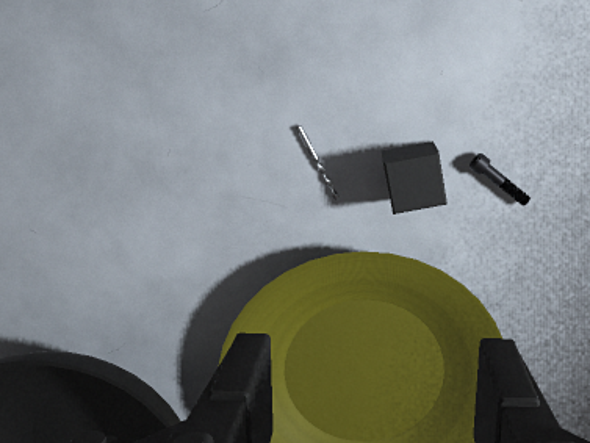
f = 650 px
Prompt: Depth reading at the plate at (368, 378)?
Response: Approx. 45.8cm

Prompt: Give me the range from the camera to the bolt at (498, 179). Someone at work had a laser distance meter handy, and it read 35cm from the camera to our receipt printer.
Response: Approx. 39.9cm

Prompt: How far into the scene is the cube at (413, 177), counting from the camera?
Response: Approx. 38.1cm

